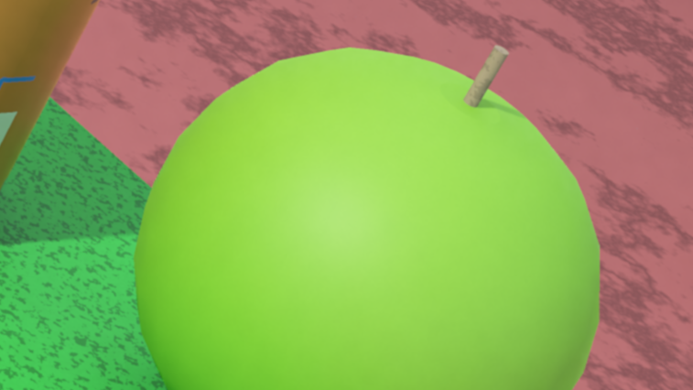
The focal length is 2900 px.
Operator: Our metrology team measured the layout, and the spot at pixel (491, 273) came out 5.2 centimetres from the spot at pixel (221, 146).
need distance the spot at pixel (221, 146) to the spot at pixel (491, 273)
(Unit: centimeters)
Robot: 5.2
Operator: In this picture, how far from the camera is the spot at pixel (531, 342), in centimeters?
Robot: 49.5
